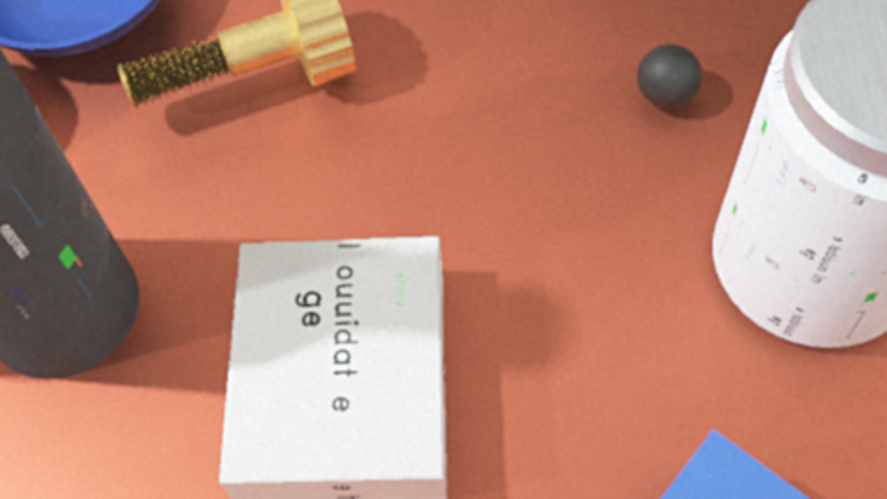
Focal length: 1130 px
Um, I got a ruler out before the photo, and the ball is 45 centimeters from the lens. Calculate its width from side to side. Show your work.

Distance from the camera = 45.0 cm (given)
Edge pixels: (637, 76), (701, 76)
Apparent span = 701 - 637 = 64 px
Physical span = distance from the camera * apparent span / focal length = 45.0 * 64 / 1130 = 2.5 cm
